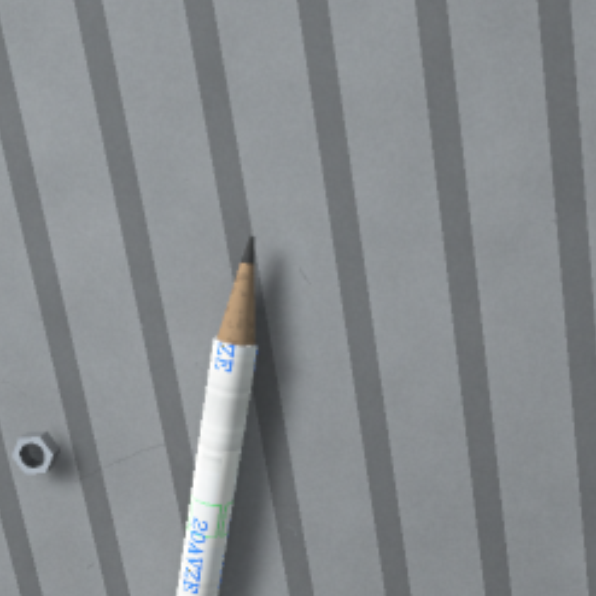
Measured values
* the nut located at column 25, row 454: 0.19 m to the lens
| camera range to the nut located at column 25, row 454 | 0.19 m. |
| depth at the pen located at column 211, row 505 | 0.179 m. |
